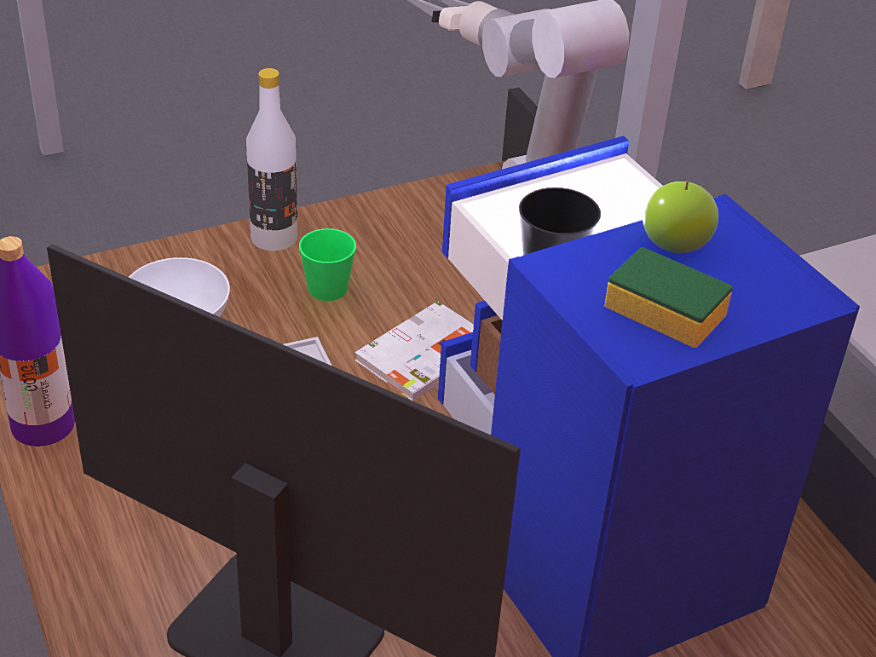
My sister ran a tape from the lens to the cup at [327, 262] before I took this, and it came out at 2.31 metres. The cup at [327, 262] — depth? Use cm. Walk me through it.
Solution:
Depth = 231.0 cm (from the question)
No estimate is needed, so the answer is 231.0 cm.
